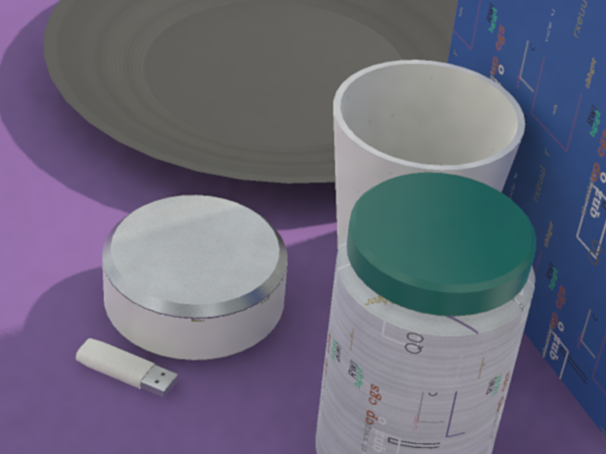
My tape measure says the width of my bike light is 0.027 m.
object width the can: 0.082 m
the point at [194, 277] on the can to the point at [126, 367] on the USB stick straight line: 0.05 m
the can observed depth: 0.579 m
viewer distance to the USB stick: 0.574 m
